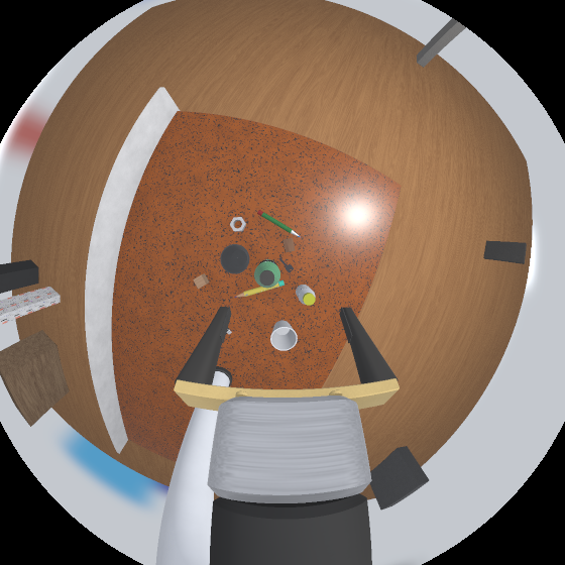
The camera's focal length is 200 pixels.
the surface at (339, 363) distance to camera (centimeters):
138
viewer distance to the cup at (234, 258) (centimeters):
54
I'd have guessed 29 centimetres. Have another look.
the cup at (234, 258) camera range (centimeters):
54
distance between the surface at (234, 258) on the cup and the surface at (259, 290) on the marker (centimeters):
11
